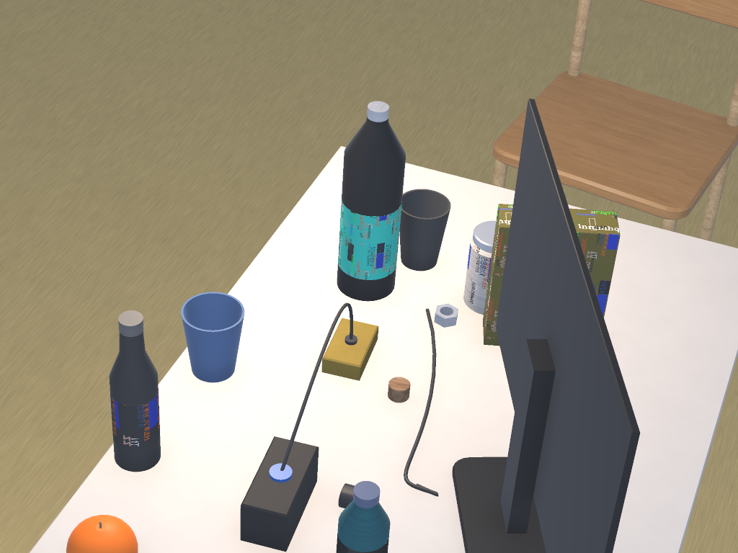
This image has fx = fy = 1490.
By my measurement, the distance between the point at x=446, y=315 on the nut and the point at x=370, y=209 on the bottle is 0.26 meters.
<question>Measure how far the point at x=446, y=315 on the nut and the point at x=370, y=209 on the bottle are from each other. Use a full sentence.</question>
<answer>The distance from the point at x=446, y=315 on the nut to the point at x=370, y=209 on the bottle is 0.26 meters.</answer>
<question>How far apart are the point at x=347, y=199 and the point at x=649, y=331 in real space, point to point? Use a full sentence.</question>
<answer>In the real scene, the point at x=347, y=199 and the point at x=649, y=331 are separated by 0.64 meters, point to point.</answer>
